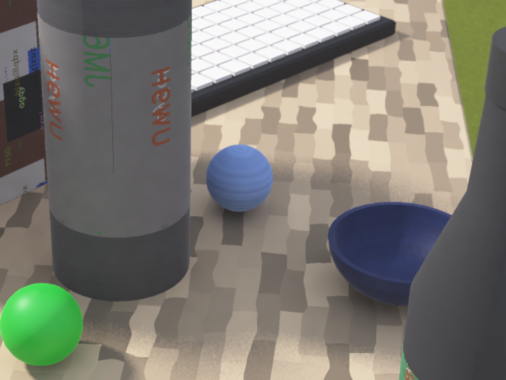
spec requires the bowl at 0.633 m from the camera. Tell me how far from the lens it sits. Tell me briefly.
Estimated at 0.663 m.

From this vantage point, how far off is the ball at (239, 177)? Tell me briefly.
About 0.682 m from the camera.

